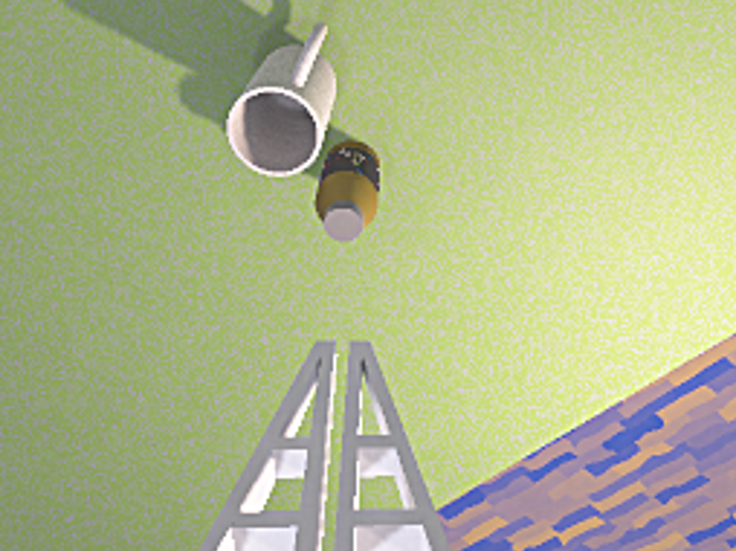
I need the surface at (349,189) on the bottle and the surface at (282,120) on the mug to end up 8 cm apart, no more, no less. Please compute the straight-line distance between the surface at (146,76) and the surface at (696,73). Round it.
I get 46 cm.
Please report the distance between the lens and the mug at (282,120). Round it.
It's about 52 cm away.
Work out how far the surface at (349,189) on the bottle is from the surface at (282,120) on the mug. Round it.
Close to 10 cm.
